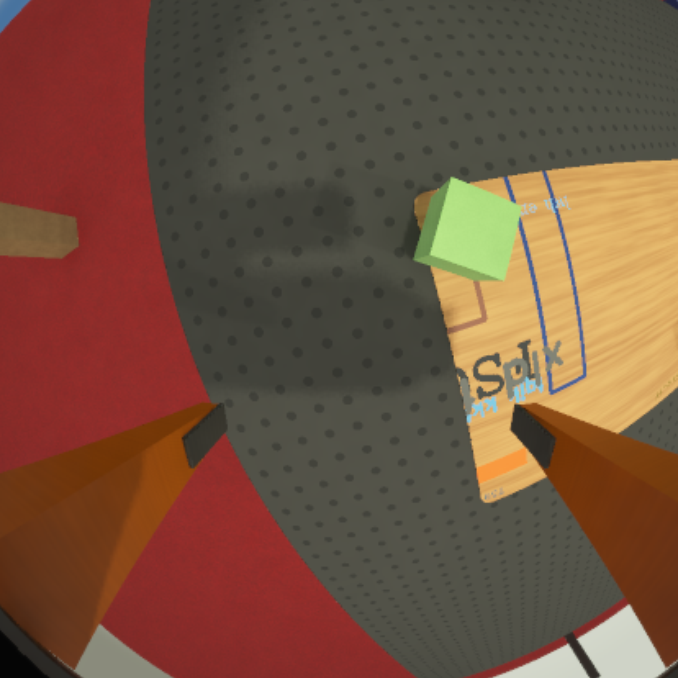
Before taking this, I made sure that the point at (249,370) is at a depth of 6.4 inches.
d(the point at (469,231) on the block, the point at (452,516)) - 7.1 inches
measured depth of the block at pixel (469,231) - 4.3 inches
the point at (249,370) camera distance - 6.4 inches
